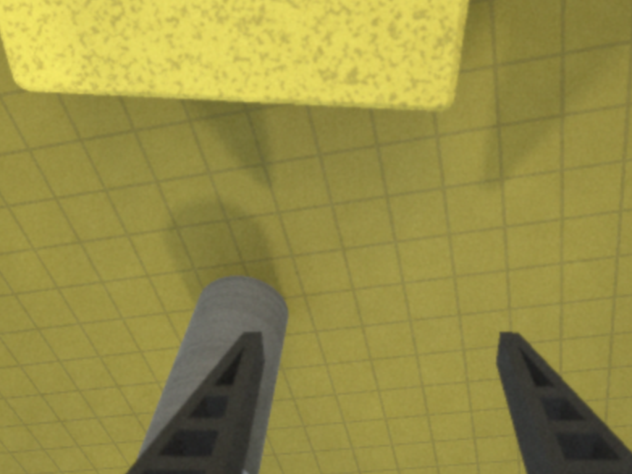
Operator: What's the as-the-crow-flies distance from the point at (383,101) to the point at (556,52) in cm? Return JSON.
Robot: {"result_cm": 5.5}
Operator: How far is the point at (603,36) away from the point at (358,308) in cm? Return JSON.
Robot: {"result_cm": 11.9}
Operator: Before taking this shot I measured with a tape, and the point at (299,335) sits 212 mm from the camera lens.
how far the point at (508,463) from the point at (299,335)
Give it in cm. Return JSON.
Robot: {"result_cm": 11}
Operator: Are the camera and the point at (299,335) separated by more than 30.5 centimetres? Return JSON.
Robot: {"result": false}
